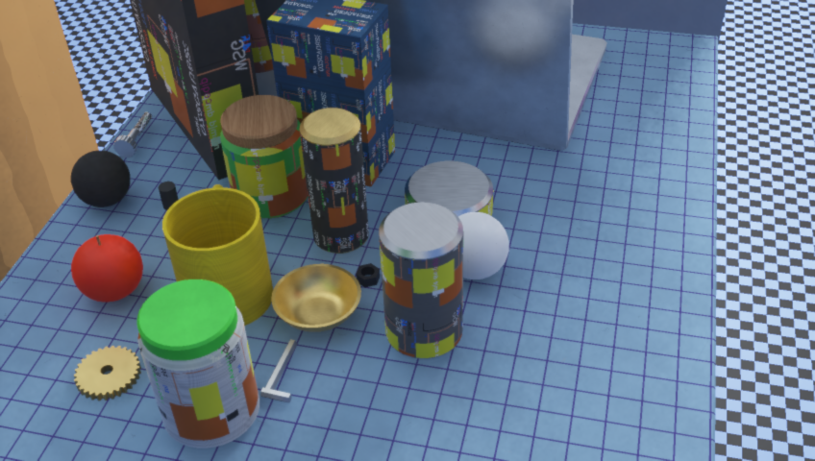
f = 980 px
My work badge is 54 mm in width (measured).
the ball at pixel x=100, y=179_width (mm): 55
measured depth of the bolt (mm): 1028
